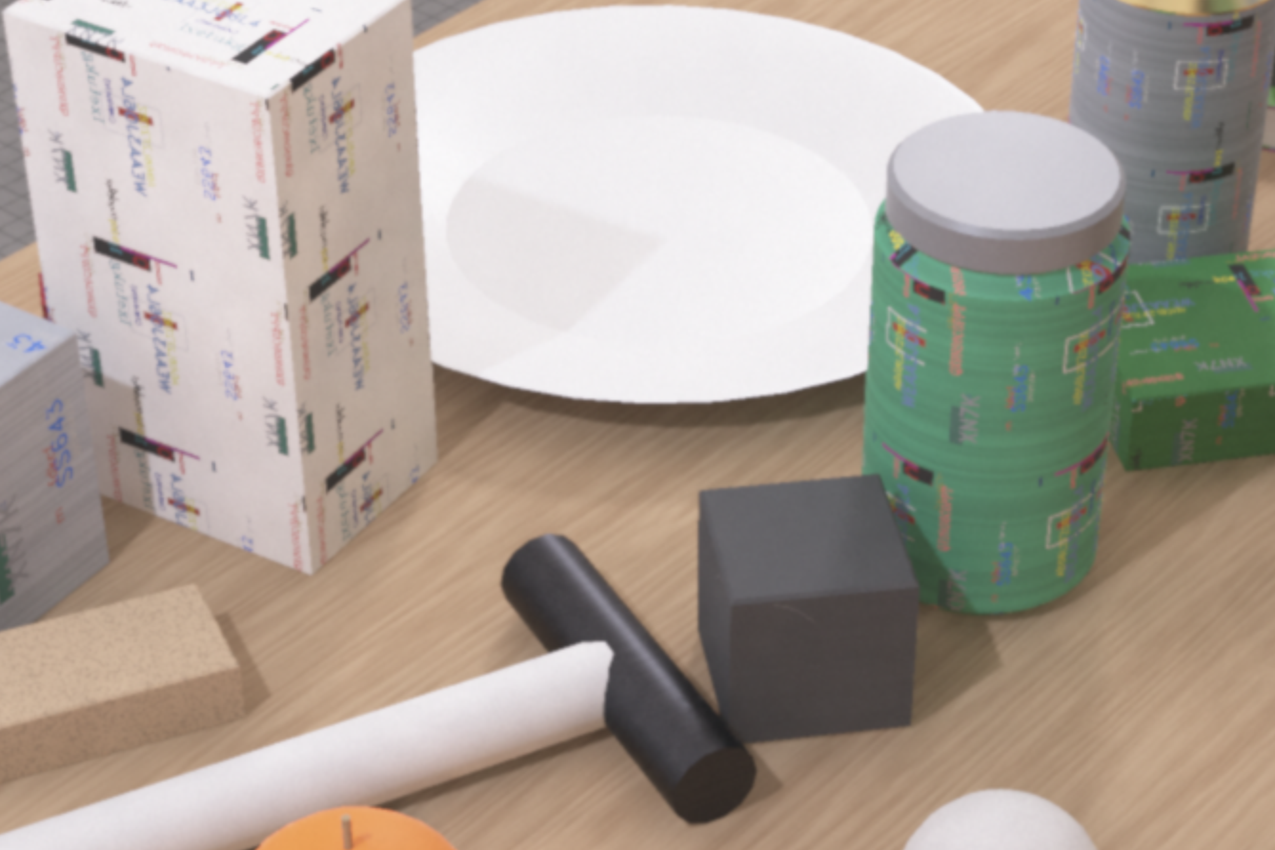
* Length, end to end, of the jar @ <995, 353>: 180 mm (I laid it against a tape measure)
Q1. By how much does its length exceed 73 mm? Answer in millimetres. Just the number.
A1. 107

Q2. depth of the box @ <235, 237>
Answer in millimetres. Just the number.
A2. 1115

